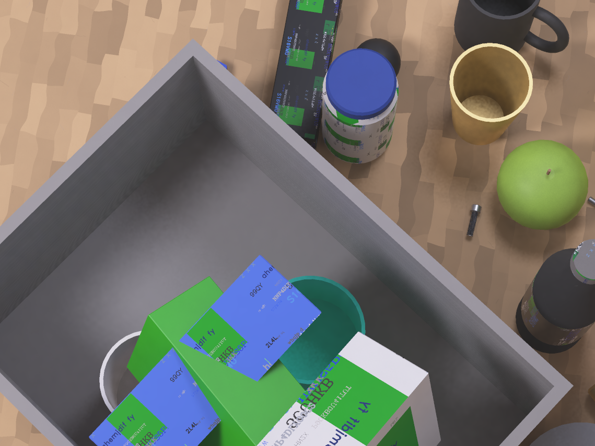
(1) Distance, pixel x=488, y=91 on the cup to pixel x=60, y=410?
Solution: The straight-line distance between pixel x=488, y=91 on the cup and pixel x=60, y=410 is 46 cm.
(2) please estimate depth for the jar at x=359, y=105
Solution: The jar at x=359, y=105 sits 134 cm from the camera.
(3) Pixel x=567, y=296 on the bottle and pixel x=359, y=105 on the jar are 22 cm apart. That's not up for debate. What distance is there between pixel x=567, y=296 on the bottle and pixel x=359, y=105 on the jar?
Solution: Pixel x=567, y=296 on the bottle and pixel x=359, y=105 on the jar are 22 cm apart.
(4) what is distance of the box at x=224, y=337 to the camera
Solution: The z-distance from the camera to the box at x=224, y=337 is 119 cm.
